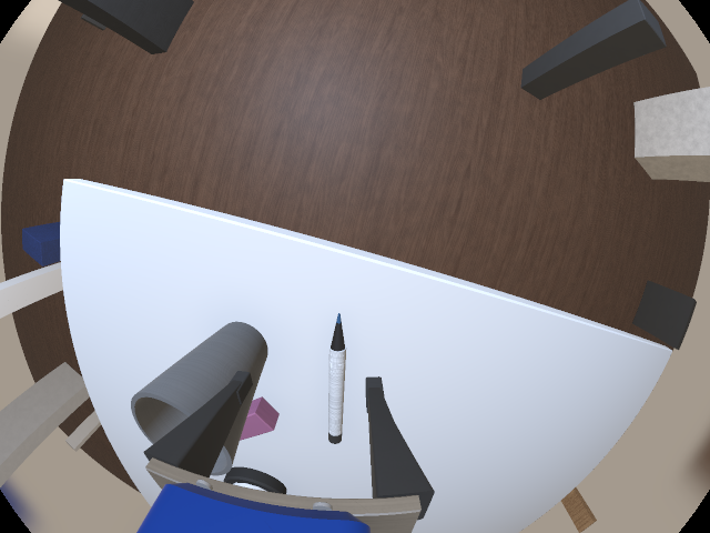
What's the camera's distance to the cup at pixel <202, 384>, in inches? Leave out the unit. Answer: 4.5
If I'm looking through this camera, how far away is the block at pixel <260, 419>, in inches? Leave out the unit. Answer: 7.7
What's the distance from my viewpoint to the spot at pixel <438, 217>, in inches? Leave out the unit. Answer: 42.2
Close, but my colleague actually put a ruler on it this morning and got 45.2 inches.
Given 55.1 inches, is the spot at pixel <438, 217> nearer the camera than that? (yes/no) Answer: yes
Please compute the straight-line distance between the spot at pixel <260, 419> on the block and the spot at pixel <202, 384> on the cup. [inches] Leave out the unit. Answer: 4.7
